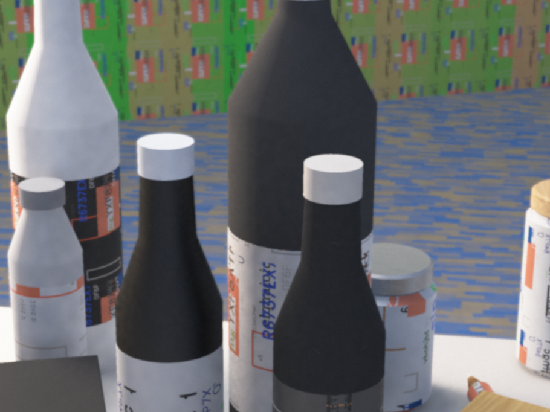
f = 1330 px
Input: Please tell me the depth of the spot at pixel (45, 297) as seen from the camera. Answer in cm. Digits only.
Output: 87.3
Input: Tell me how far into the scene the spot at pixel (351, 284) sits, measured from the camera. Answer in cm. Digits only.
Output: 67.9
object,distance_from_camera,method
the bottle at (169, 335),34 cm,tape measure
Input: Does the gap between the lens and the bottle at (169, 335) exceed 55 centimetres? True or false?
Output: false
